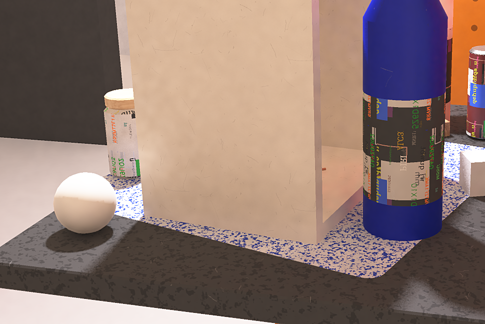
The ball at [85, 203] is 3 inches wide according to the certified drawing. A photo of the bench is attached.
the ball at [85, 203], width 3 inches
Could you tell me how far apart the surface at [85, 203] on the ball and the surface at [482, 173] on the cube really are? Straight line: 21.3 inches.
